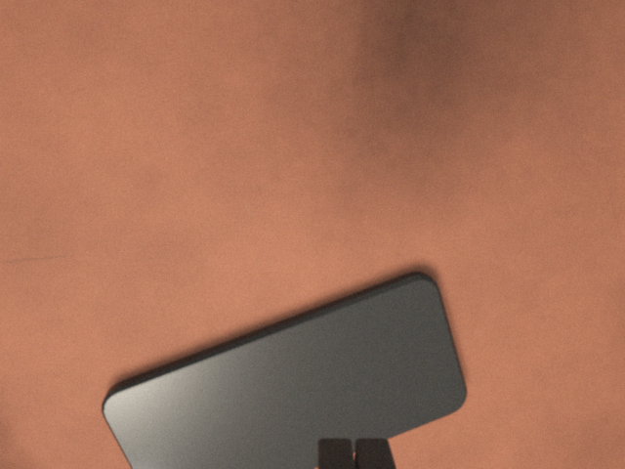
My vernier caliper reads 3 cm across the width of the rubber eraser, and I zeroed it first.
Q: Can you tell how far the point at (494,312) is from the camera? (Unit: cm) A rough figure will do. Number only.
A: 24
